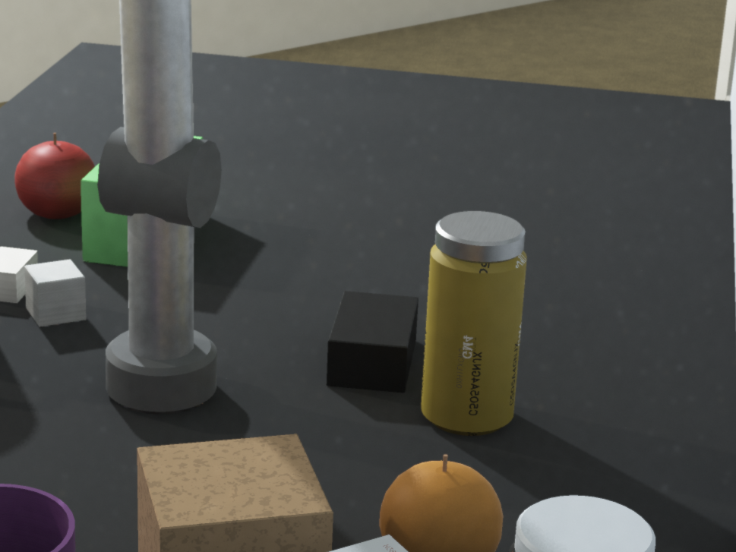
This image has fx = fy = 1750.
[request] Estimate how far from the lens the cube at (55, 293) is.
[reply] Approx. 1.302 metres
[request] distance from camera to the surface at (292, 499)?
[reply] Approx. 0.941 metres
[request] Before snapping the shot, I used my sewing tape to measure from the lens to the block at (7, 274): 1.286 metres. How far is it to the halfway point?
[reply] 0.643 metres
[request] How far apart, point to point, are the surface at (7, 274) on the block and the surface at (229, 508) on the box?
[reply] Approx. 0.454 metres
